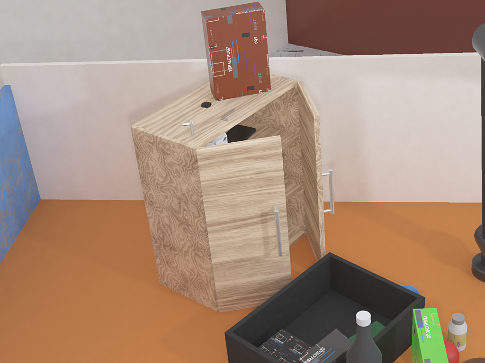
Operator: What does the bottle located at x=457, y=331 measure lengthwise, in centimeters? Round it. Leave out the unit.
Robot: 9
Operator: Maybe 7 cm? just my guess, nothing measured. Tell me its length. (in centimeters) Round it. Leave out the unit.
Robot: 9
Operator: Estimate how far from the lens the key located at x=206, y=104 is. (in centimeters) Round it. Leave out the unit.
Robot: 212
